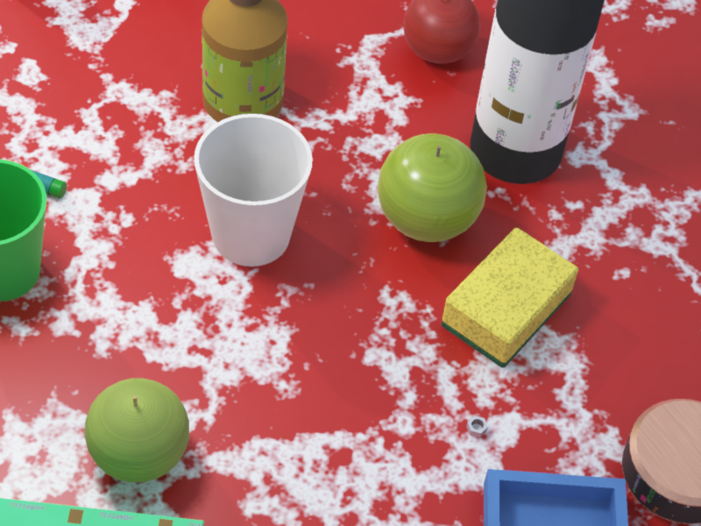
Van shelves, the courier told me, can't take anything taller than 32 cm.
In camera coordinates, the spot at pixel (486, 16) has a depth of 142.3 cm.
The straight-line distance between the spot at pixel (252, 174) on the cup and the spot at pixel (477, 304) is 20.2 cm.
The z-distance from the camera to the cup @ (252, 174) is 125.8 cm.
